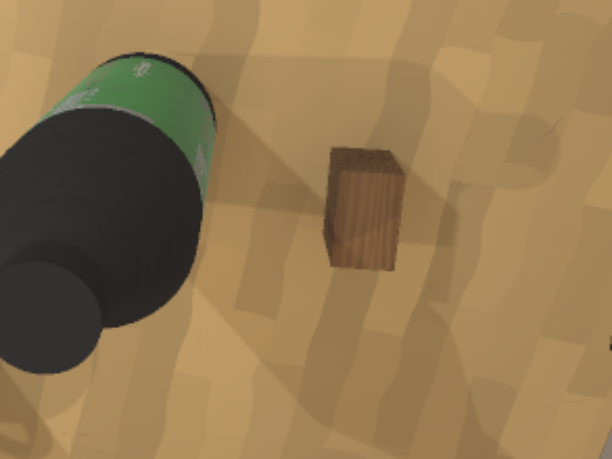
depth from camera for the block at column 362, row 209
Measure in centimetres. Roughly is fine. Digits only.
34
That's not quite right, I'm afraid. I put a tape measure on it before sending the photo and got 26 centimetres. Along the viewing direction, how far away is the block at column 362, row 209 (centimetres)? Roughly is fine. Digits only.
26
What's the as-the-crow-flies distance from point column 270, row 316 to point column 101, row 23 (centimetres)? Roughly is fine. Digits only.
13
